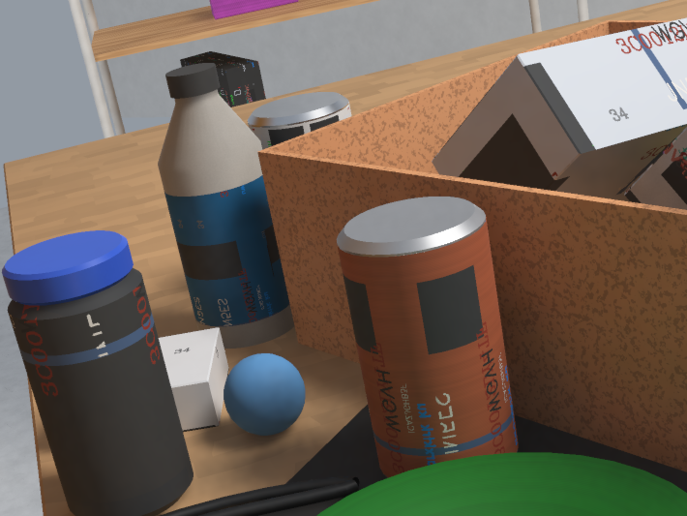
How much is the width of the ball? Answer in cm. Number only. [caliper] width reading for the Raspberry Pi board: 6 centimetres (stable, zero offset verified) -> 4
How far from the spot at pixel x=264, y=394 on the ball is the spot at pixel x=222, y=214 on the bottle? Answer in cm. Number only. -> 15
